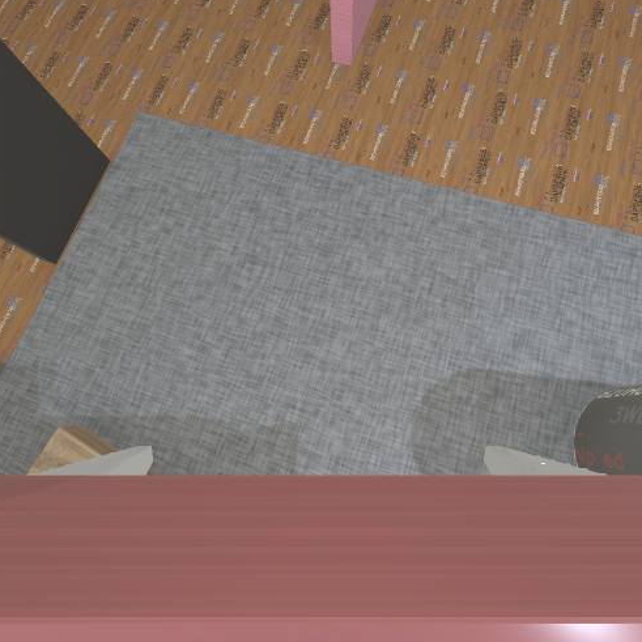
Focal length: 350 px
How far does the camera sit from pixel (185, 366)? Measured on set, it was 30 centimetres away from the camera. 30 centimetres
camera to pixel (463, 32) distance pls 206 centimetres
